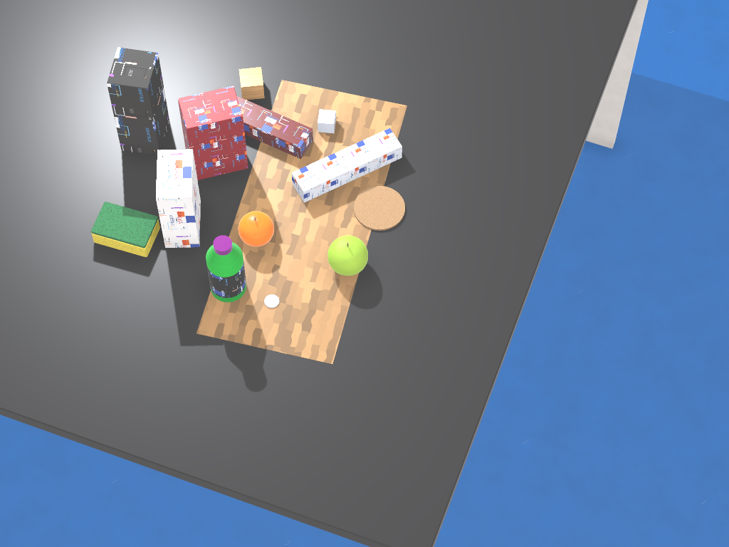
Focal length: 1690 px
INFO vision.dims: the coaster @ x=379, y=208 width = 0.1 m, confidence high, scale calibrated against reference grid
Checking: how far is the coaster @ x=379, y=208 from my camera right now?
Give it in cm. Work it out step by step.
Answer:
True span ≈ 10.0 cm (your figure)
Endpoints: (354, 208), (404, 208)
Span in the image = 404 − 354 = 50 px
Distance from the camera = focal length × true span ÷ span in the image = 1690 × 10.0 ÷ 50 = 338.0 cm
